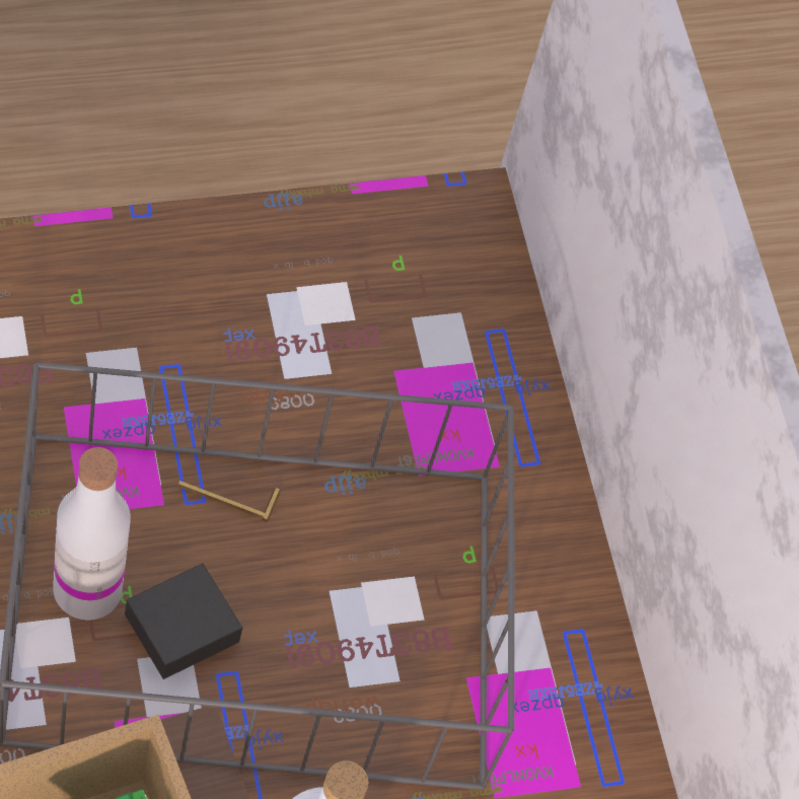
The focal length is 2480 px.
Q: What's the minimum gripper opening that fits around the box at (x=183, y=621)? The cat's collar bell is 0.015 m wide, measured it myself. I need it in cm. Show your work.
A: Depth ≈ 209.9 cm
Opposite edges: (141, 642), (224, 600)
Span in pixels = √((224 - 141)² + (642 - 600)²) = 93 px
Actual span = depth · span in pixels / focal length = 209.9 · 93 / 2480 = 7.9 cm
